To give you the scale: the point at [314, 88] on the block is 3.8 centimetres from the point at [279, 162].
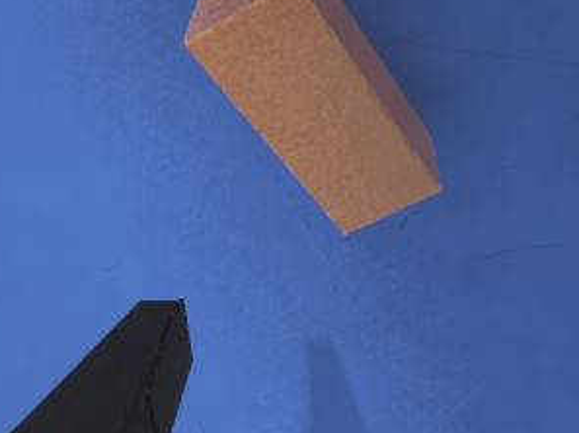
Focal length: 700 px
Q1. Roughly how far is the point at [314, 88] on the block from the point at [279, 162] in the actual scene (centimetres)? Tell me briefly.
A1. 3.8 centimetres, as you mentioned.

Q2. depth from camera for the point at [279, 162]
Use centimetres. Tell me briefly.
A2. 15.6 centimetres from the camera.

